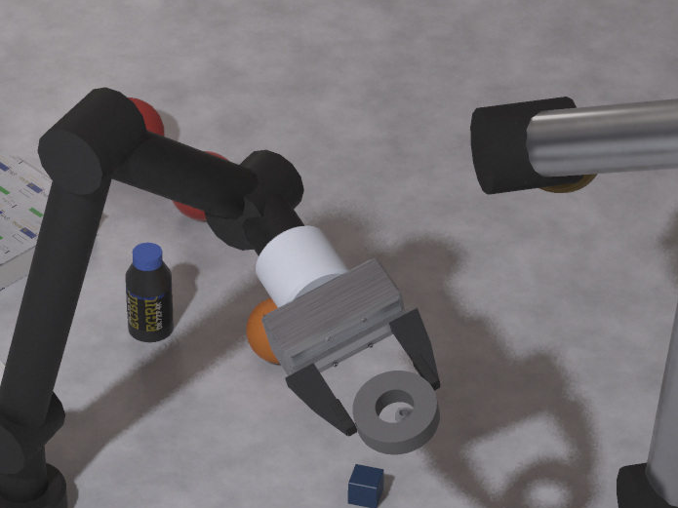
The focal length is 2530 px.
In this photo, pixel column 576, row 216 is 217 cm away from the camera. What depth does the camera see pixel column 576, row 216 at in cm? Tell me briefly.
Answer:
Along the camera's viewing axis, pixel column 576, row 216 is 217 cm out.
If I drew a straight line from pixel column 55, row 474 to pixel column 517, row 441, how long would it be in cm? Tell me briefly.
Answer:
The Euclidean distance from pixel column 55, row 474 to pixel column 517, row 441 measures 36 cm.
